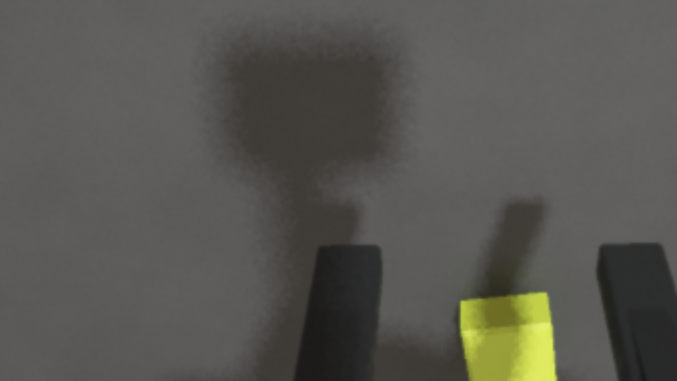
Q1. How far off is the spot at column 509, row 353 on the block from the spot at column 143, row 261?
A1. 9.7cm

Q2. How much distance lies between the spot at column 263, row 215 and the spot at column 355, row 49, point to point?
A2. 5.2cm

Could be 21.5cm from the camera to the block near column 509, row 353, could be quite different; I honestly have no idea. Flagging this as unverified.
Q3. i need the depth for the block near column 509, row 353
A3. 21.4cm

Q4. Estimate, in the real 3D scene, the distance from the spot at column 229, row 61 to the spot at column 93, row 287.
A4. 8.2cm

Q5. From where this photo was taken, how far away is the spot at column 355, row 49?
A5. 17.8cm

